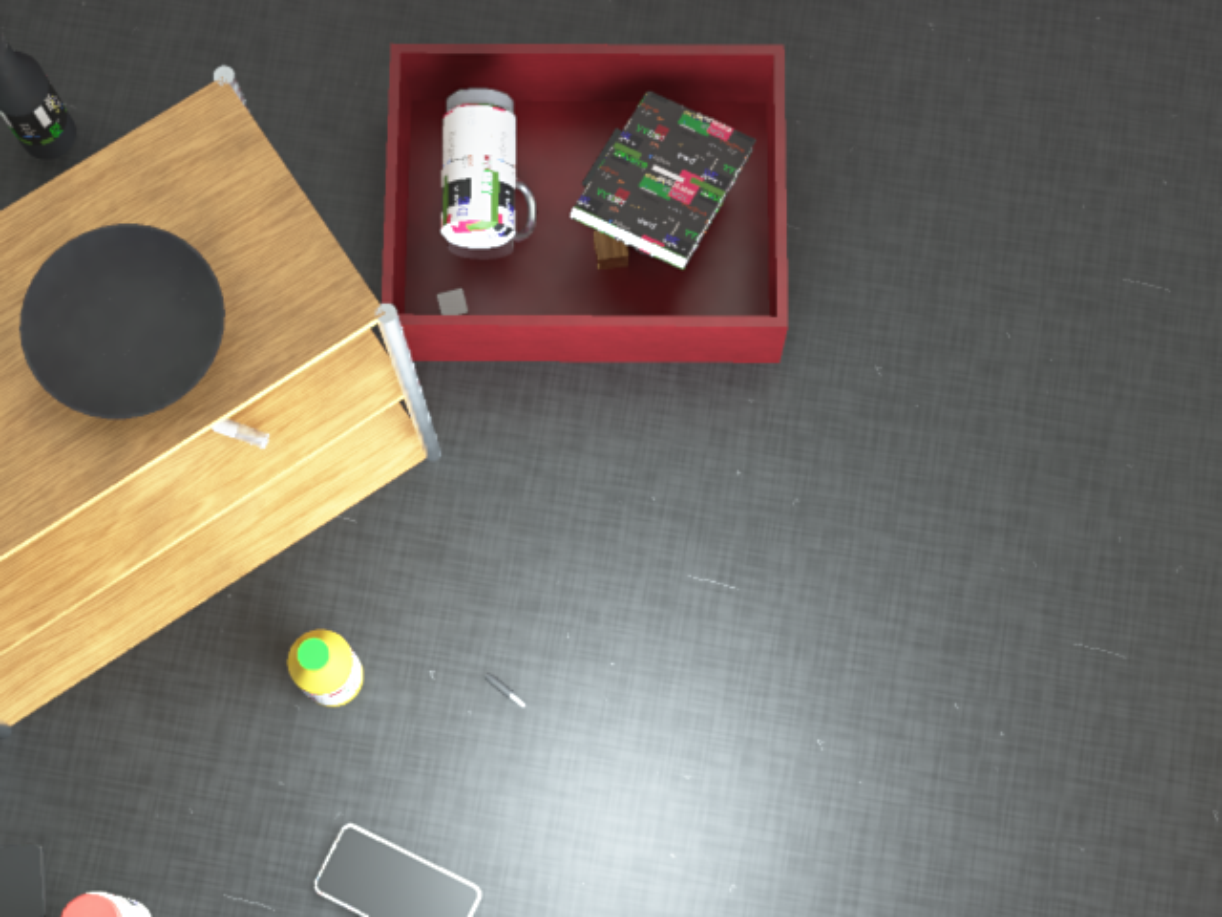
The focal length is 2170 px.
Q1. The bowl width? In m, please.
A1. 0.16

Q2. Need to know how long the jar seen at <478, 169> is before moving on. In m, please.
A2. 0.16

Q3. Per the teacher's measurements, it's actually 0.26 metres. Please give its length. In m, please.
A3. 0.26

